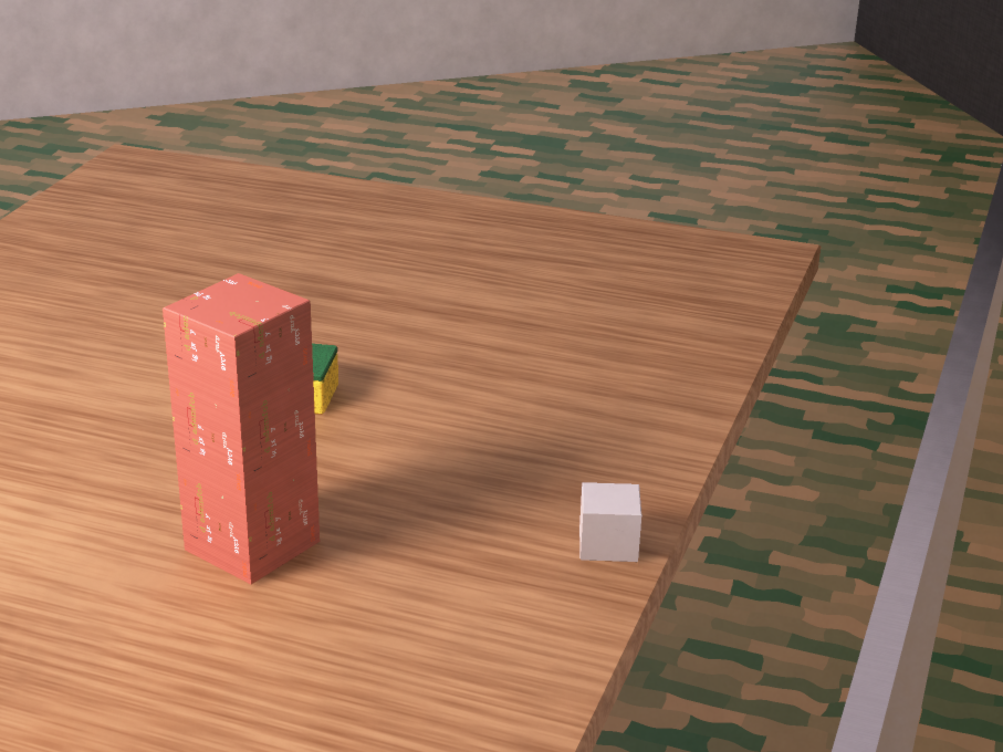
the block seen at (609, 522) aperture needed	0.04 m
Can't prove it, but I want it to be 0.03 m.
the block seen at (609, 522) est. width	0.04 m
